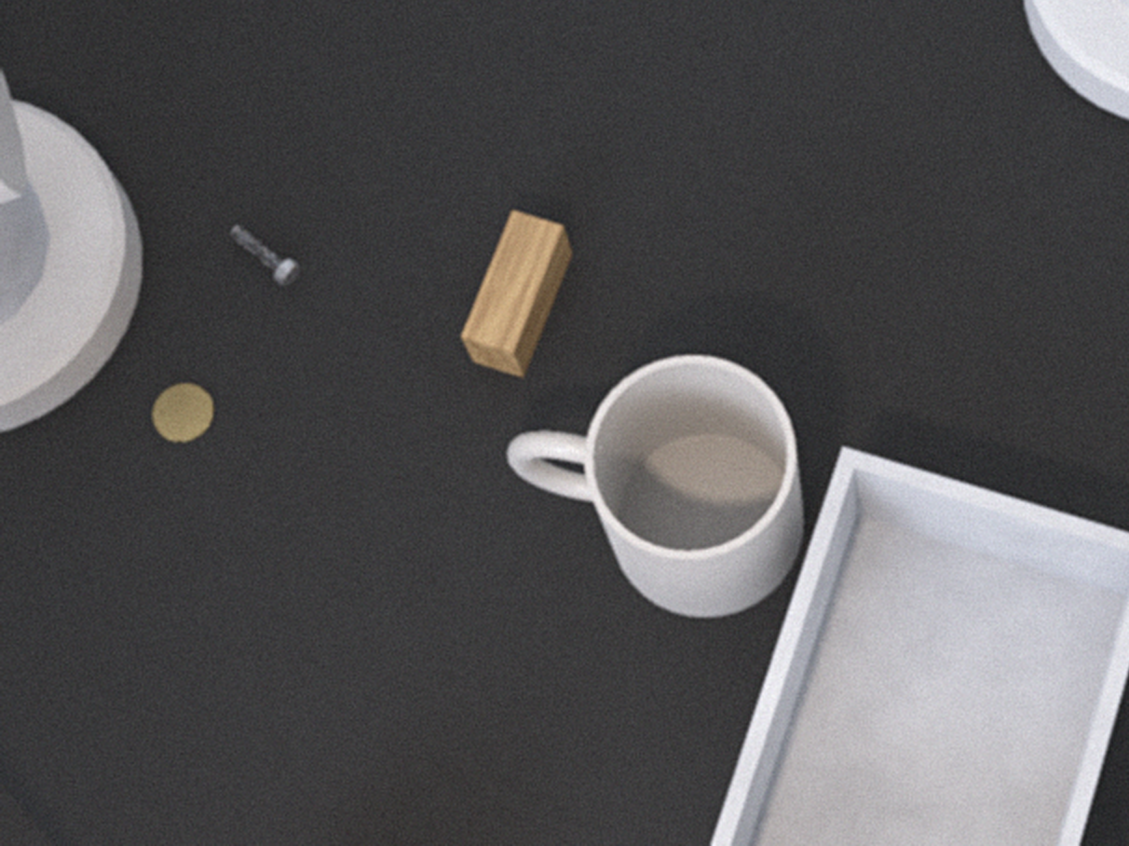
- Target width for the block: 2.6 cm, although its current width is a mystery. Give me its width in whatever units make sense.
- 2.9 cm
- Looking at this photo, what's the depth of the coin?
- 109.2 cm
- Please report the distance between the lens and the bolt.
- 110.9 cm
